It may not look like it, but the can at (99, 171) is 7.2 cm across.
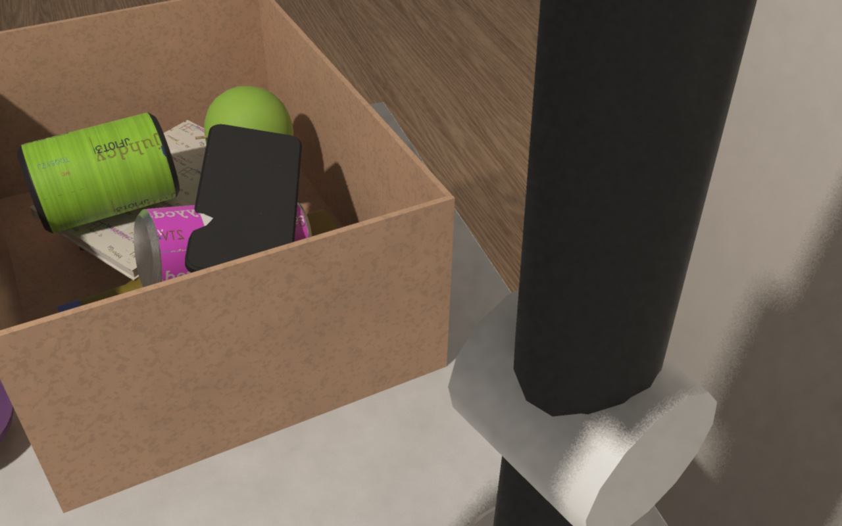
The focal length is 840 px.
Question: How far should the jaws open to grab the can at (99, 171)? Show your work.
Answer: Real size = 7.2 cm (given)
So the width is 7.2 cm.
